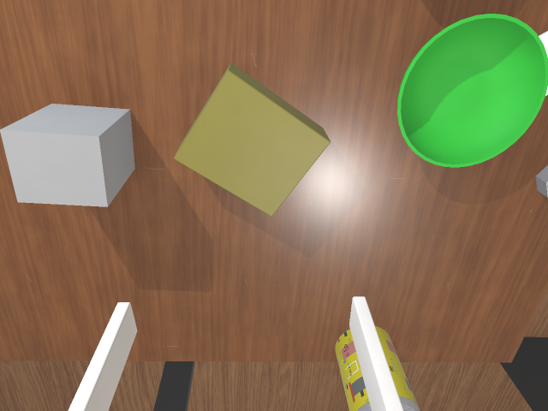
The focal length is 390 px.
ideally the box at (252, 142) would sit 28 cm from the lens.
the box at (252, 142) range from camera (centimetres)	33.2
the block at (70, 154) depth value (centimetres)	29
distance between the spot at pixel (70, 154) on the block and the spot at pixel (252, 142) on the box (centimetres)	14.1
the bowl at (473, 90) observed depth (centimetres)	36
